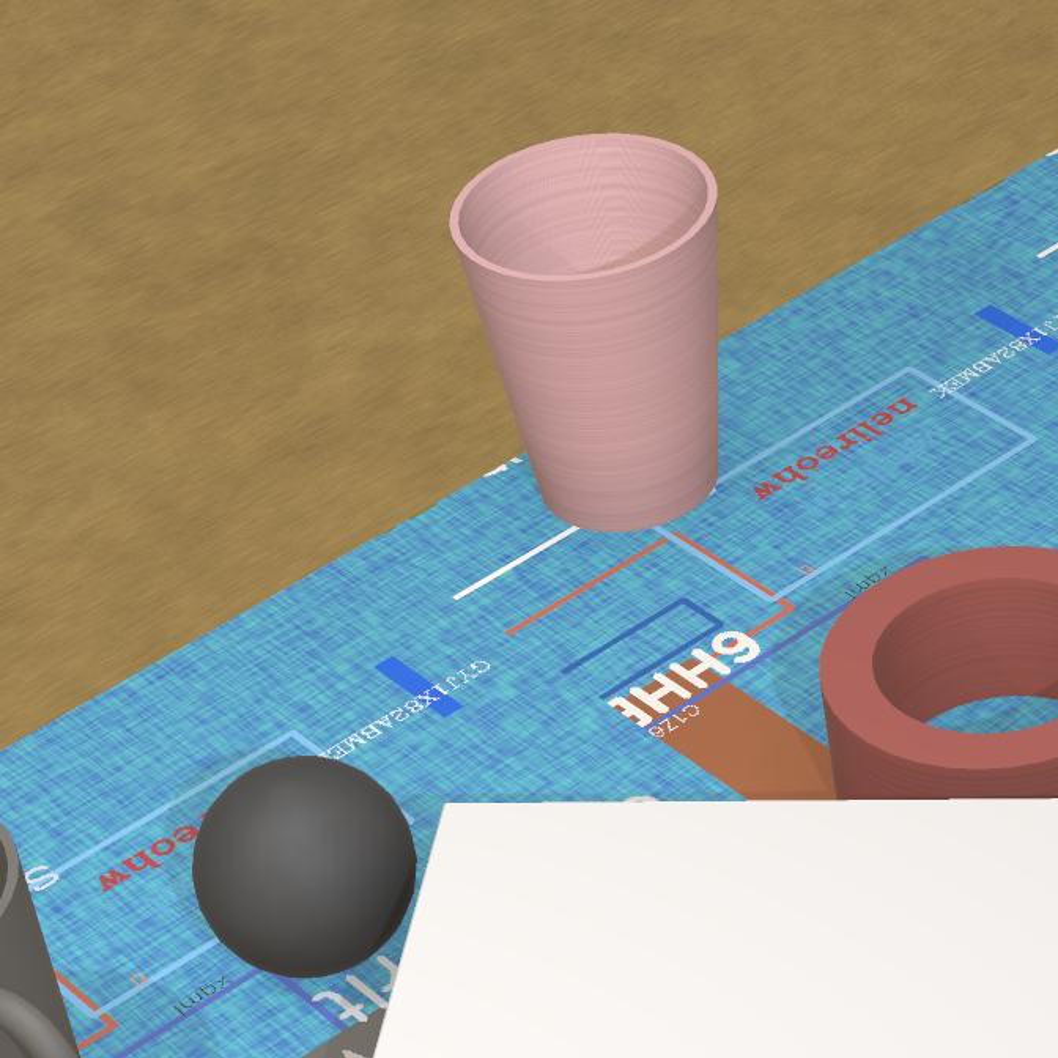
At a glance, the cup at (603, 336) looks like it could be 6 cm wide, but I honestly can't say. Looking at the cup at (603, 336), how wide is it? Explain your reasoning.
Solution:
Distance from the camera ~ 138.8 cm
Edge pixels: (486, 333), (716, 332)
Span in the image = sqrt((716 - 486)**2 + (333 - 332)**2) = 230 px
Focal length ~ 4190 px
Physical span = distance from the camera * span in the image / focal length = 138.8 * 230 / 4190 = 7.6 cm
